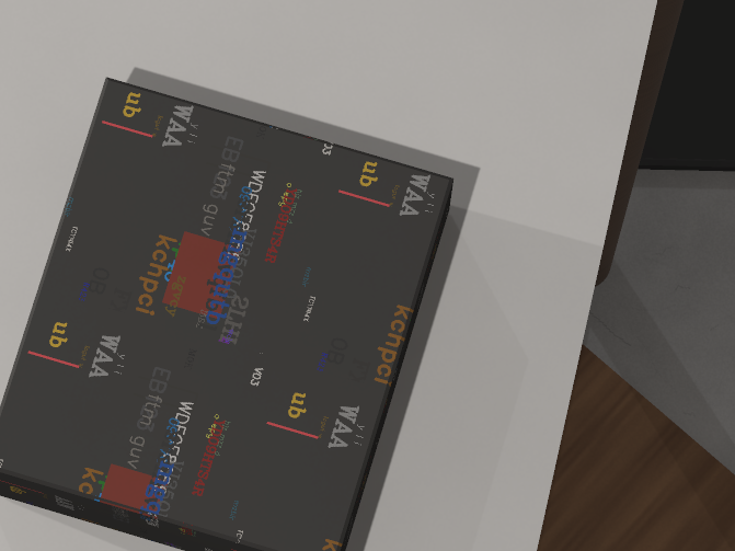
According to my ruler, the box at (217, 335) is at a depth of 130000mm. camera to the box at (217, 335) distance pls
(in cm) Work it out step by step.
130000mm can't be right, so I'll go by the picture.
Physical size: about 8.0 cm
Edge pixels: (41, 280), (395, 388)
Apparent size = sqrt((395 - 41)^2 + (388 - 280)^2) = 370 px
Focal length: about 5200 px
Depth = focal length * physical size / apparent size = 5200 * 8.0 / 370 = 112.4 cm
